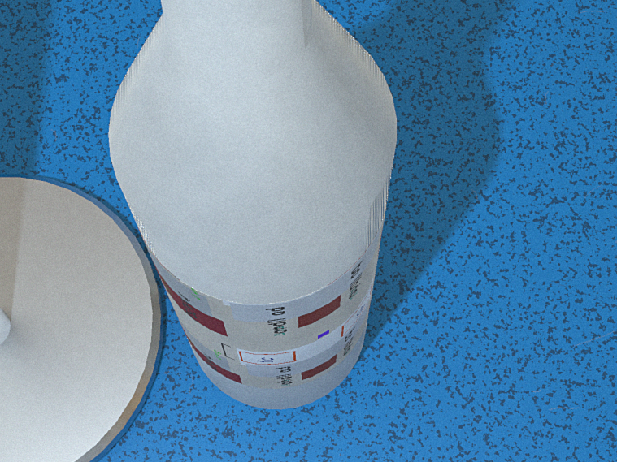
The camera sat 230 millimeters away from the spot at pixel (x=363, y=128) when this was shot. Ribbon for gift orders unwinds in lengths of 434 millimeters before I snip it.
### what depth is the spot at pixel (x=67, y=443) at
377 millimeters

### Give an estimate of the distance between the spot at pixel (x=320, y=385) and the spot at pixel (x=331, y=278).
118 millimeters

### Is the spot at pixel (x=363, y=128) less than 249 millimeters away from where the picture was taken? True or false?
True

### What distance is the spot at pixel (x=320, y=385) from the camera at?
375 millimeters

